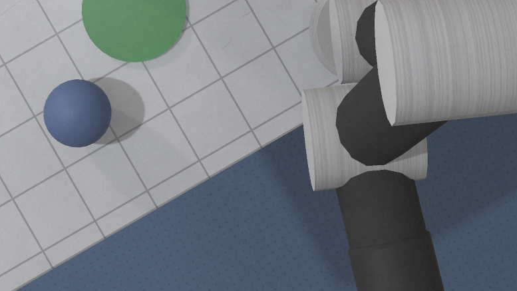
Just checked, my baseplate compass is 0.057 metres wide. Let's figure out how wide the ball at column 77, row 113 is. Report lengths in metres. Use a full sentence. The physical width of the ball at column 77, row 113 comes out to 0.06 metres.
